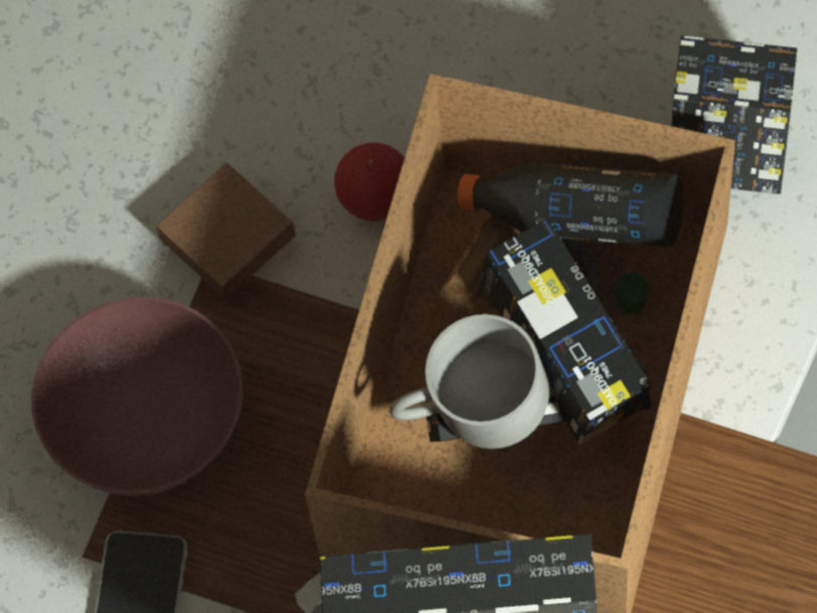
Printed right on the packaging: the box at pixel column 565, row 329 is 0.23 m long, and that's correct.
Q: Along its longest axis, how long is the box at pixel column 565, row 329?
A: 0.23 m.
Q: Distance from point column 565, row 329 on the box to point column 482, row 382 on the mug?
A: 0.11 m.
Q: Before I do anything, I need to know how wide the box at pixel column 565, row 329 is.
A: 0.09 m.
